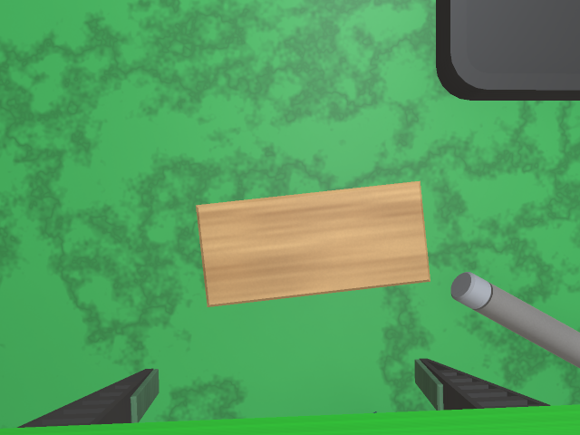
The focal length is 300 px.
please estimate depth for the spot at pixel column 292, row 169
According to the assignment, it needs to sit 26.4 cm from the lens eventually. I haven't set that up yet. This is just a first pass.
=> Around 14.1 cm.
